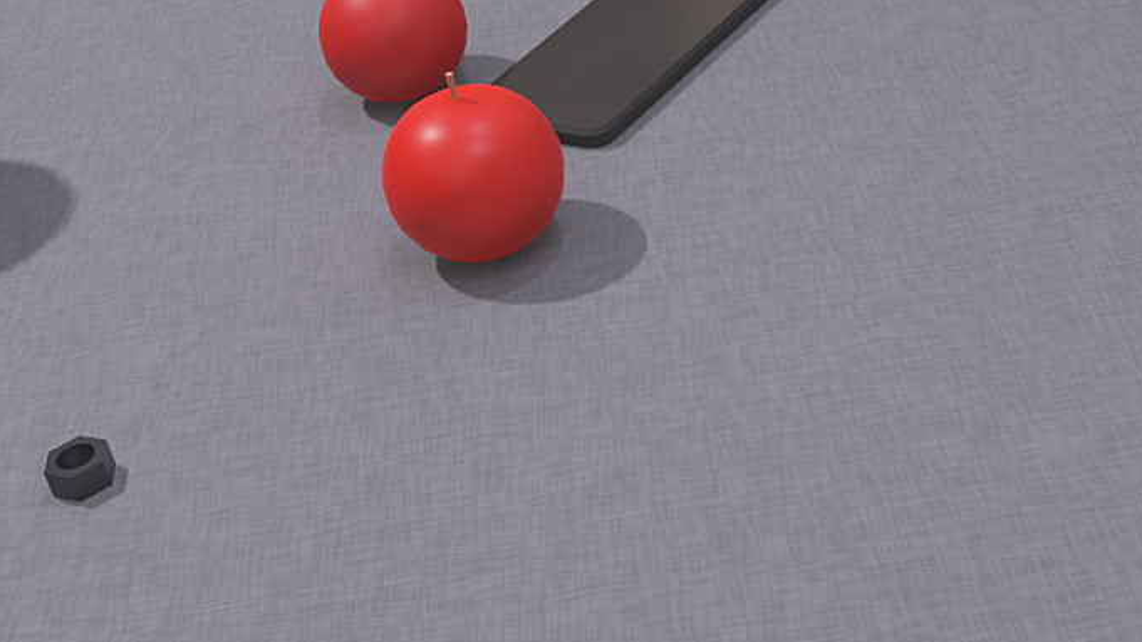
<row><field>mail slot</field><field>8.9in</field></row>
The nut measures 0.8in across.
